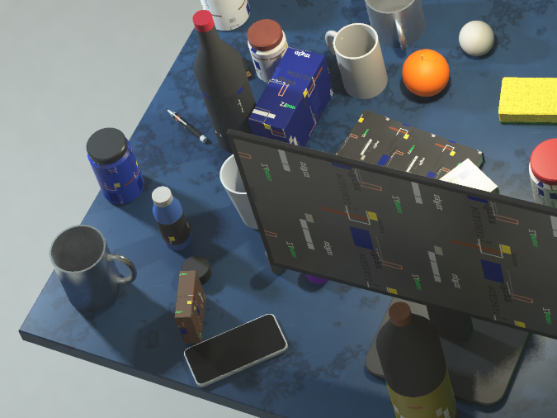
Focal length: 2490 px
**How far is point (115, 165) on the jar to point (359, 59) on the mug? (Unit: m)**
About 0.42 m apart.

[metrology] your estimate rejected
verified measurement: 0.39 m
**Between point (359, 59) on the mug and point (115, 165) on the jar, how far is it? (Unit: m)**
Based on your figure, 0.39 m.

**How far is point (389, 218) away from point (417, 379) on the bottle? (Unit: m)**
Straight line: 0.21 m.

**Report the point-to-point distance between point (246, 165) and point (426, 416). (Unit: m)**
0.41 m

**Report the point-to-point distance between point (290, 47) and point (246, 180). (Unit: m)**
Straight line: 0.45 m.

